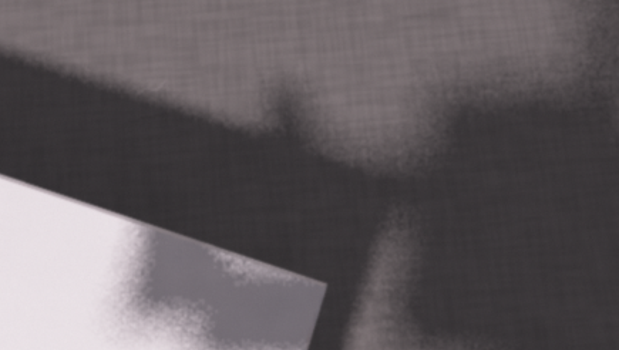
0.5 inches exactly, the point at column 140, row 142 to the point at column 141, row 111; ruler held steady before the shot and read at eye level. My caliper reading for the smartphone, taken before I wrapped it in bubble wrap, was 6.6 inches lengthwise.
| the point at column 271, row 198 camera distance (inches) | 13 |
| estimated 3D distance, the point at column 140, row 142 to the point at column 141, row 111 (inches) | 0.5 |
